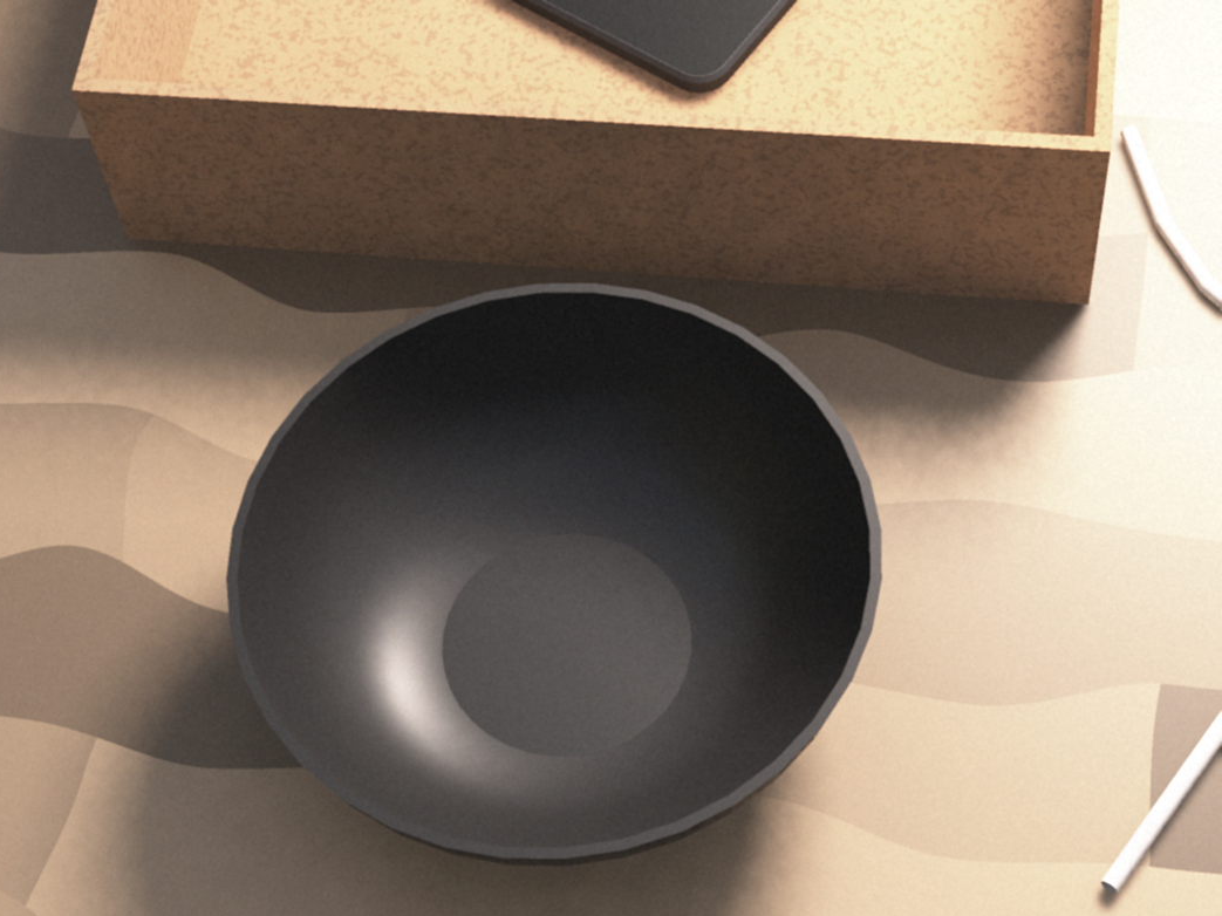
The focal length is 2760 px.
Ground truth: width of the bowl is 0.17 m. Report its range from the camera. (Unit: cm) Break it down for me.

Physical span ≈ 17.0 cm, as given
Edges: (226, 574), (881, 574)
Span in pixels = 881 - 226 = 655 px
Distance from the camera = focal length * physical span / span in pixels = 2760 * 17.0 / 655 = 71.6 cm
